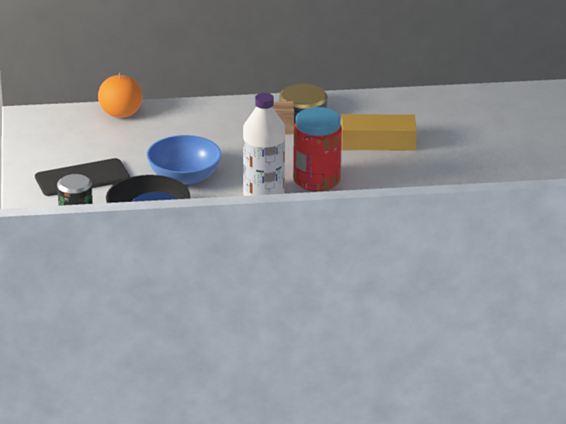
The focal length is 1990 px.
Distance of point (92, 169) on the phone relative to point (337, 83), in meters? About 0.74 metres.
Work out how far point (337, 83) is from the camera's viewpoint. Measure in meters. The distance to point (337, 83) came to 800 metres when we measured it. It looks closer to 3.9 metres, so I'd double-check that 800 metres.
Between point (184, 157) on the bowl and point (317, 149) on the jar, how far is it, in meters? About 0.25 metres.
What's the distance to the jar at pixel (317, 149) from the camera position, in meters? About 3.23 metres.
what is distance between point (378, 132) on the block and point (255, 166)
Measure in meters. About 0.28 metres.
